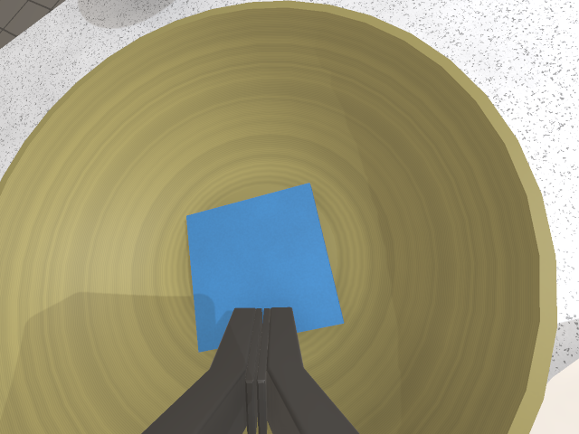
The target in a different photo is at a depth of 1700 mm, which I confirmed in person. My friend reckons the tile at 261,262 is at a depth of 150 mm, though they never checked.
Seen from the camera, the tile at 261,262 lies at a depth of 118 mm.
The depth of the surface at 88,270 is 117 mm.
